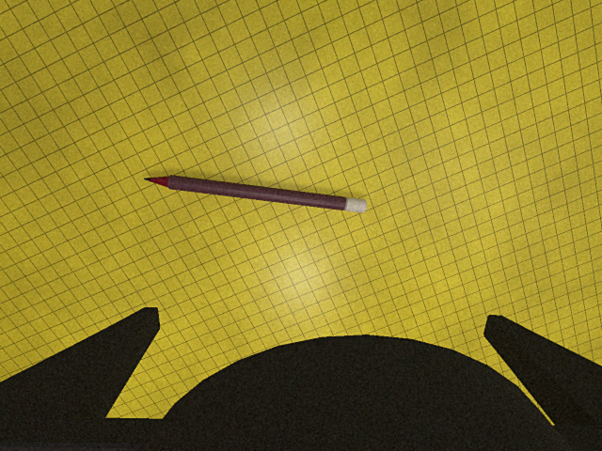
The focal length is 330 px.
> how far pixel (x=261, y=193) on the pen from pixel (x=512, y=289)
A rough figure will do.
Approximately 19 centimeters
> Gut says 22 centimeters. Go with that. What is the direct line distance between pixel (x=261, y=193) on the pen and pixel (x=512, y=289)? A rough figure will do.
Approximately 19 centimeters
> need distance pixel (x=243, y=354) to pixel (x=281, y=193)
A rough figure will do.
Approximately 13 centimeters
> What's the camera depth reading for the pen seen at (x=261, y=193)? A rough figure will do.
Approximately 20 centimeters
